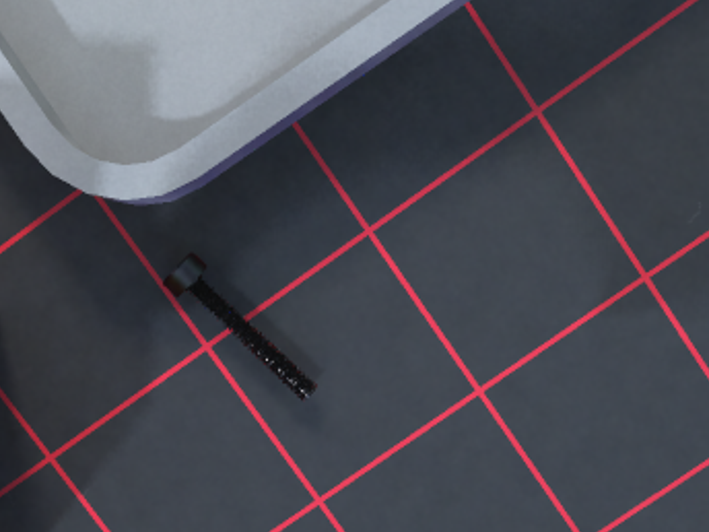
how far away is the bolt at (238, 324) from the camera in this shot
16.1 cm
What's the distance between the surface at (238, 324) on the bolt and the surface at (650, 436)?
9.7 cm
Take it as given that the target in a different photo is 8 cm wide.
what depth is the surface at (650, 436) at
18.2 cm
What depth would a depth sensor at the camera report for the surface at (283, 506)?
17 cm
